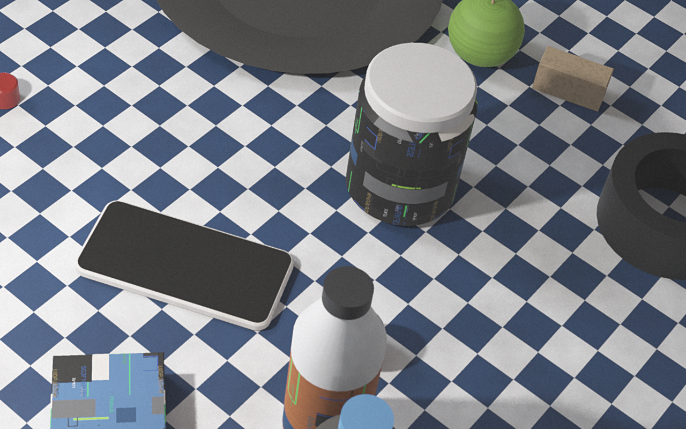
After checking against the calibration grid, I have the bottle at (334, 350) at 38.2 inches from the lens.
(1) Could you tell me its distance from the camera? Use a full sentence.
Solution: The distance between the lens and the bottle at (334, 350) is 38.2 inches.
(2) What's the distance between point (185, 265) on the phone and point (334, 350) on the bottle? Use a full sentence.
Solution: Measured point to point, point (185, 265) on the phone and point (334, 350) on the bottle are 10.8 inches apart.
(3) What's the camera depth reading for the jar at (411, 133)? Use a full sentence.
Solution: The range from the camera to the jar at (411, 133) is 46 inches.
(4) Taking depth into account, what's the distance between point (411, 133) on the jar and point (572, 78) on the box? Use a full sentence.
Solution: A string stretched from point (411, 133) on the jar to point (572, 78) on the box would measure 11.2 inches.
